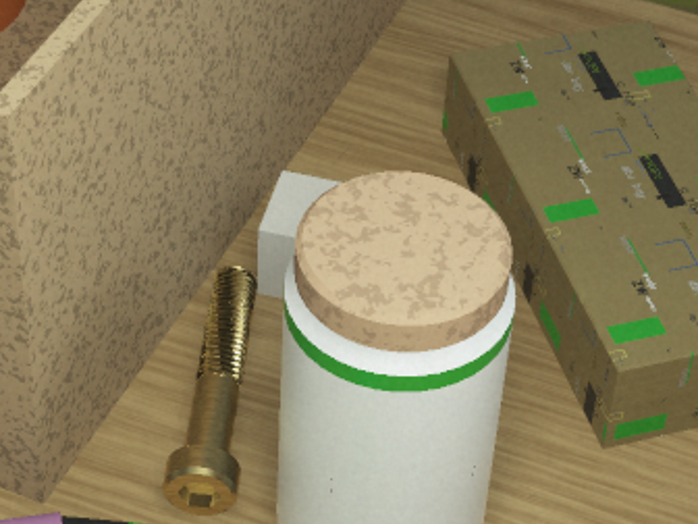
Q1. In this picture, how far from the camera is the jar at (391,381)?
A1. 0.614 meters

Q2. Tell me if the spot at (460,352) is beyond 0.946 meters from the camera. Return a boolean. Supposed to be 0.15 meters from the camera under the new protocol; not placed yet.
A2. false

